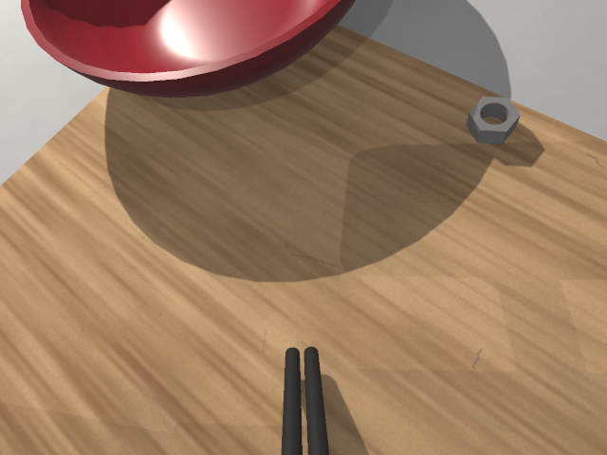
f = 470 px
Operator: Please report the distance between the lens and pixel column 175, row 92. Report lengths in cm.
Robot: About 14.4cm.
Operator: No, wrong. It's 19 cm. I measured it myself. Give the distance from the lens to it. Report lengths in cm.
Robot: It's 19cm away.
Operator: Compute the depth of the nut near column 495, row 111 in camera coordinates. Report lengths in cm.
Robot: 19.7cm.
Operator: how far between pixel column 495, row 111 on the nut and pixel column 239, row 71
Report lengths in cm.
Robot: It comes to 10.6cm.
